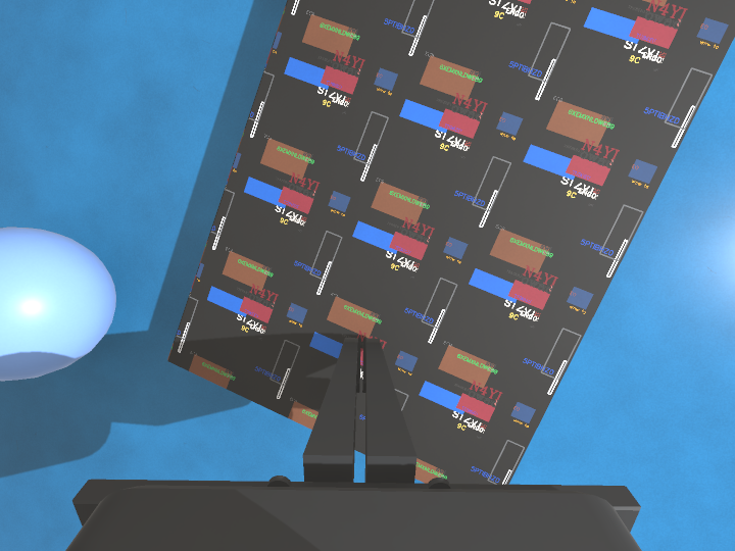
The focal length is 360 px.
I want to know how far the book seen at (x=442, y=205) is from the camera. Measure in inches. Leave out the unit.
5.7

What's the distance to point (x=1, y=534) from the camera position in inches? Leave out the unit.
8.6

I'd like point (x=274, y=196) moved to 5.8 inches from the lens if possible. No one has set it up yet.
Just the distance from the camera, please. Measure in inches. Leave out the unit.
6.1

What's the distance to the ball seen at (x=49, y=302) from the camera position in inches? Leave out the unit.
5.6

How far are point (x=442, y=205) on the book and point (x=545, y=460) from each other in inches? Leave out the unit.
5

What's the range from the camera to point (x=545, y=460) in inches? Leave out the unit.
6.6

